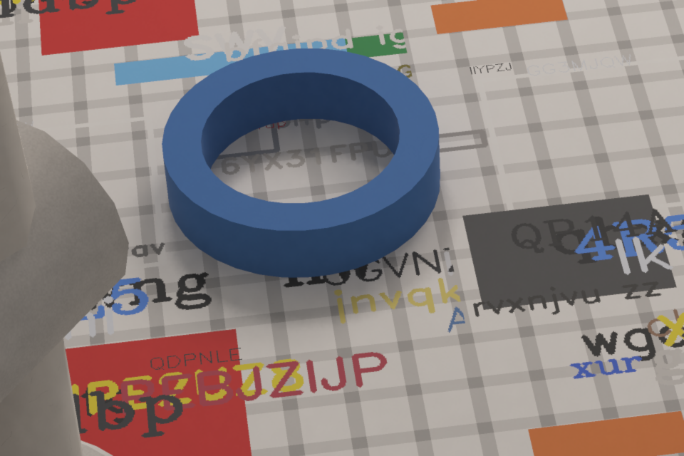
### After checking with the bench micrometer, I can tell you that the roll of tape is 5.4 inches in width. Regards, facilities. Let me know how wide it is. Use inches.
5.4 inches.

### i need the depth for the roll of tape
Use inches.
Approximately 51.2 inches.

